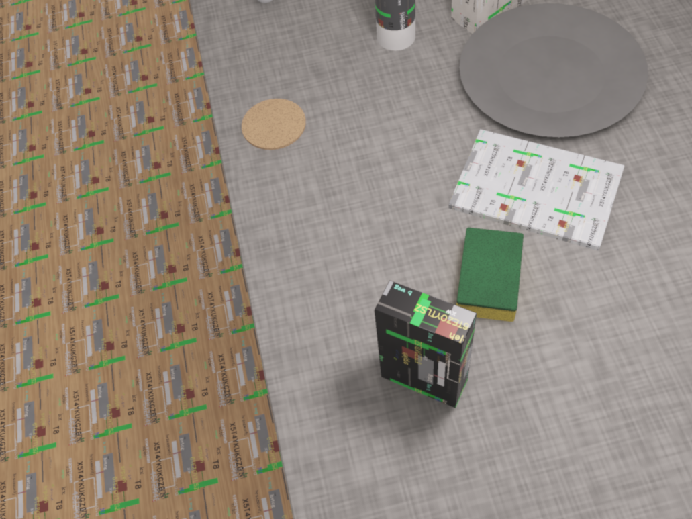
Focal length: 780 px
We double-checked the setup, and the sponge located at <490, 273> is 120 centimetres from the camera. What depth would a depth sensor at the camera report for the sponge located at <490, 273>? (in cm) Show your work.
Depth = 120.0 cm (given)
So the depth is 120.0 cm.
